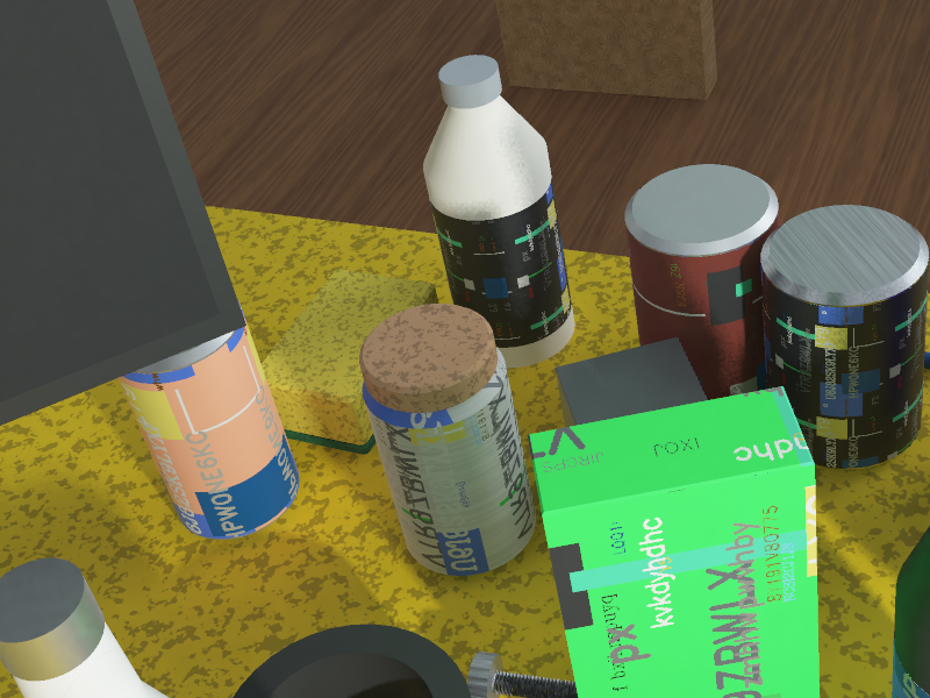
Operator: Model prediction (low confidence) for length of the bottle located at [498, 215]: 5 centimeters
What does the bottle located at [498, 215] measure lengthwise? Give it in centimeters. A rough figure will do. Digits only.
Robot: 17
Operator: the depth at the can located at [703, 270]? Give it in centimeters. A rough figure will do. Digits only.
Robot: 67
